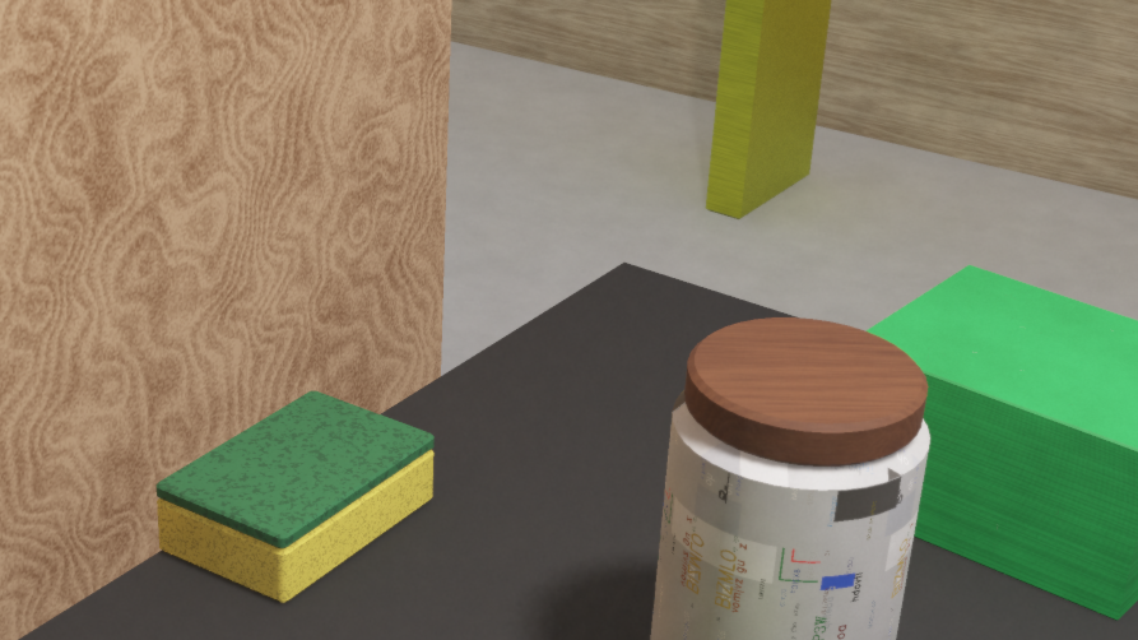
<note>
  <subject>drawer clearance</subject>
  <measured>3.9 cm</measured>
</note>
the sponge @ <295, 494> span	10.4 cm
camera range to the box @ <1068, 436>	75.1 cm
